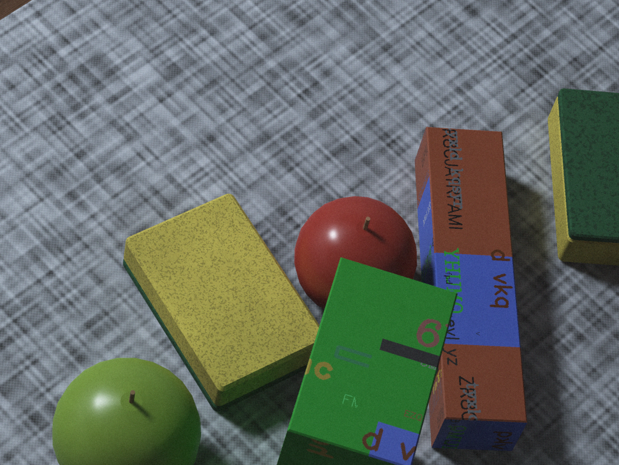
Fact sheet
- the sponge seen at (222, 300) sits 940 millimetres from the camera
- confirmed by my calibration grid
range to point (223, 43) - 1046 millimetres.
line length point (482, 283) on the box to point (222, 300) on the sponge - 124 millimetres.
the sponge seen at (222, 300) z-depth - 940 millimetres.
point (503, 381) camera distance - 930 millimetres.
